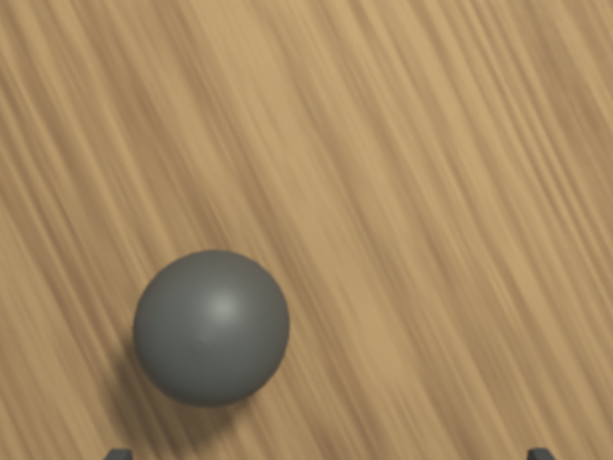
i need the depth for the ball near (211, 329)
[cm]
Looks like 22.4 centimeters.
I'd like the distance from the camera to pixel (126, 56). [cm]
Pixel (126, 56) sits about 27.6 centimeters away.
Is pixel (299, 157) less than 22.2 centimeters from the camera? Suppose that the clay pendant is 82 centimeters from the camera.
nope
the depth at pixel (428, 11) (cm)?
27.2 centimeters or so.
